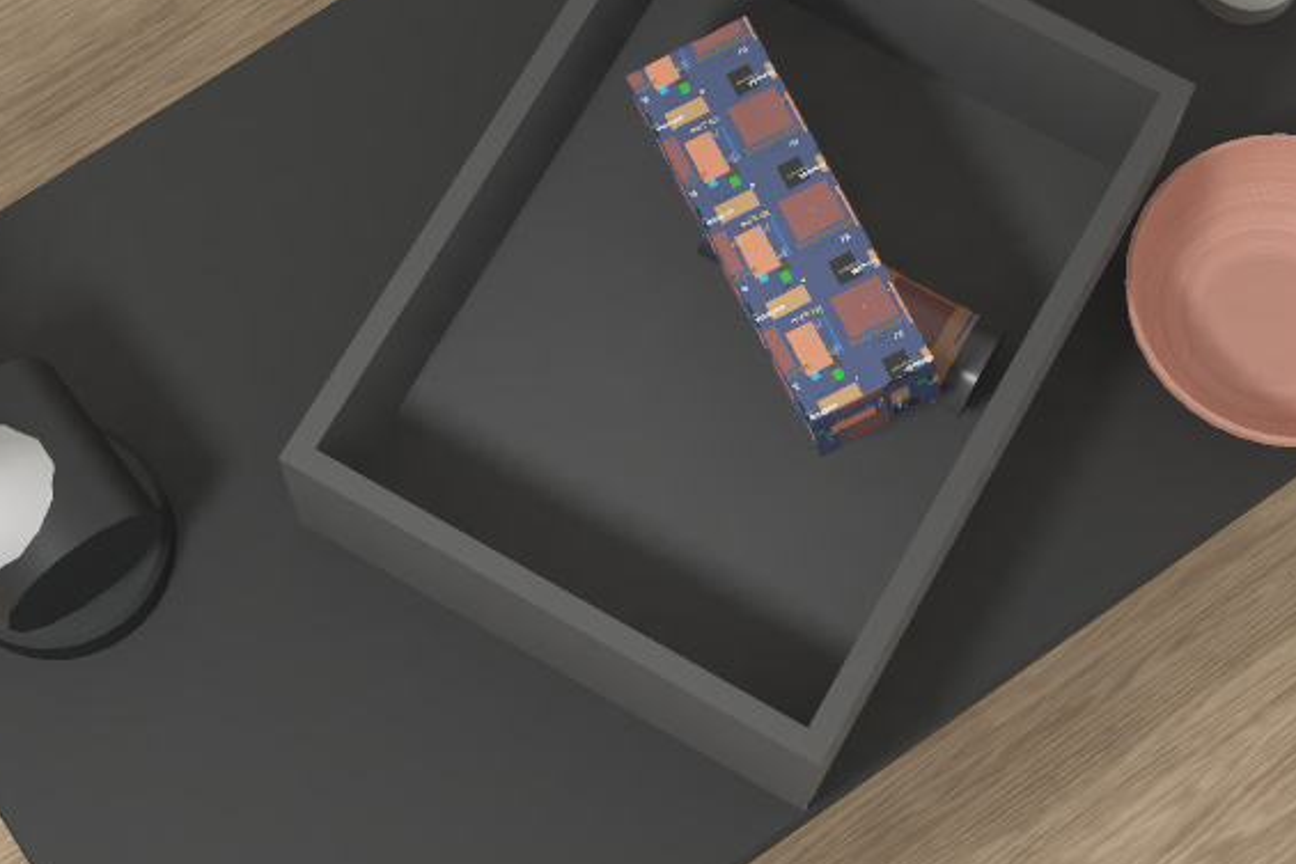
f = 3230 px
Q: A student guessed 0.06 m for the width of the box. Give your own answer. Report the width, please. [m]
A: 0.07
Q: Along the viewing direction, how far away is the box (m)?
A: 1.61
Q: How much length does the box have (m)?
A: 0.22
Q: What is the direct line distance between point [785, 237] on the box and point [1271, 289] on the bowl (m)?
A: 0.29
